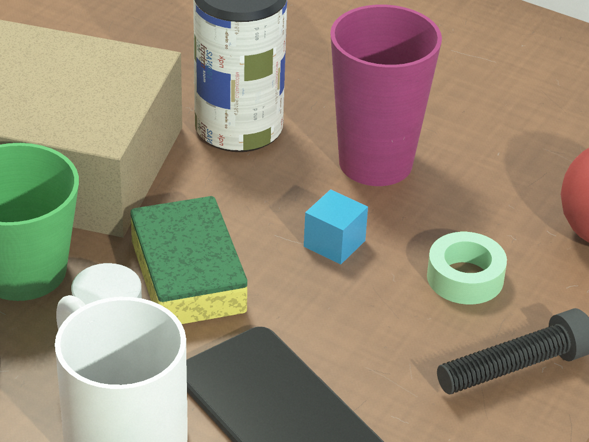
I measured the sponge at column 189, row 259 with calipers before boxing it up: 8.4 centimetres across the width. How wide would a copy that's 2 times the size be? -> That would be 16.8 centimetres.
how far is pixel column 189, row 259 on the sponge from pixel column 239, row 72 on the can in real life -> Between pixel column 239, row 72 on the can and pixel column 189, row 259 on the sponge, the distance is 20.5 centimetres.
